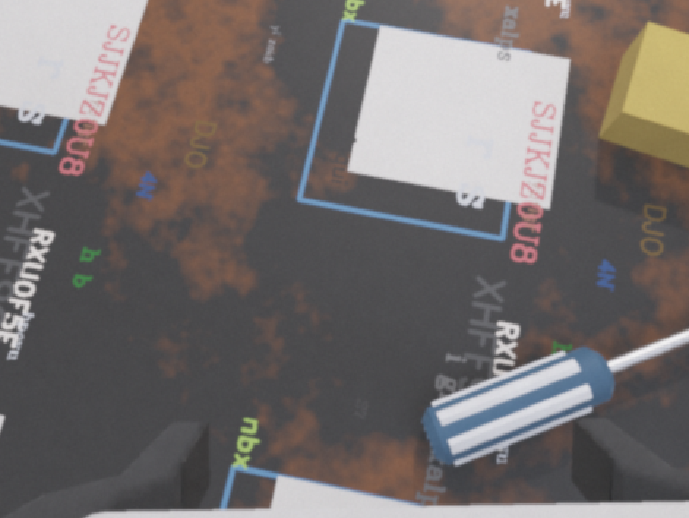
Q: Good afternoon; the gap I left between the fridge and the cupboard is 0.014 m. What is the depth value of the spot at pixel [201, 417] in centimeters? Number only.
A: 20
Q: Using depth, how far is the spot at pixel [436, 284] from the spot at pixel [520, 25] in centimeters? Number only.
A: 11.2
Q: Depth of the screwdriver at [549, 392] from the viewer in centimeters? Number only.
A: 17.5
